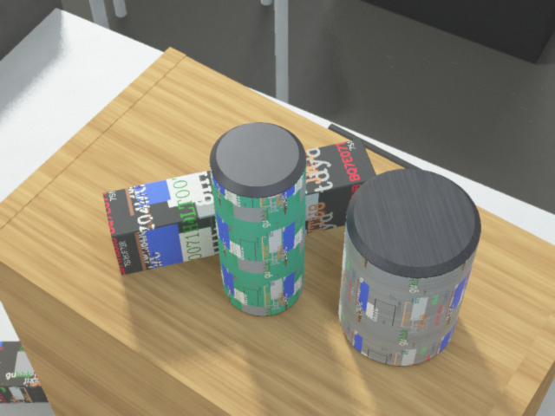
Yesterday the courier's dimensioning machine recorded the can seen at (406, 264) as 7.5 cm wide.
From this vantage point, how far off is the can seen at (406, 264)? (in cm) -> 52.7
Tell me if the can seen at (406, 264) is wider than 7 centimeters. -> Yes.
